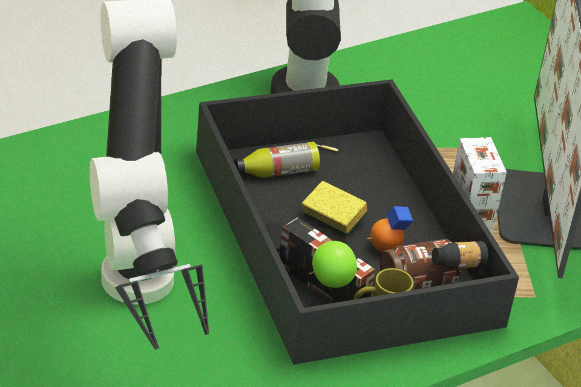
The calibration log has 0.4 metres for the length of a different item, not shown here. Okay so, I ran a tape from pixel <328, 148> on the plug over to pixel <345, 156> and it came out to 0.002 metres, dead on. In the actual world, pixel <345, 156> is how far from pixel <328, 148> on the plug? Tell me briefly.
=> That 0.002 metres doesn't fit this picture. I'd estimate 0.04 metres.
